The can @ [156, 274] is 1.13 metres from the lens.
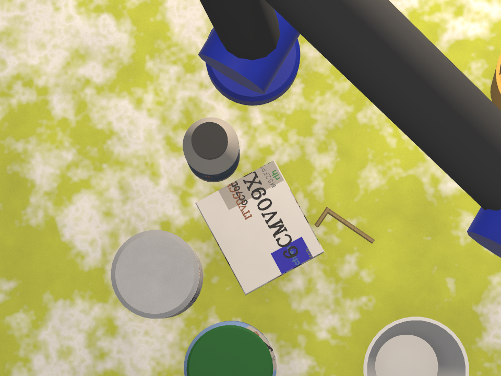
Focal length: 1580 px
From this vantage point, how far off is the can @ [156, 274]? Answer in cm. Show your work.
Distance from the camera = 113.0 cm (as stated)
There's nothing to calculate: the depth is 113.0 cm.
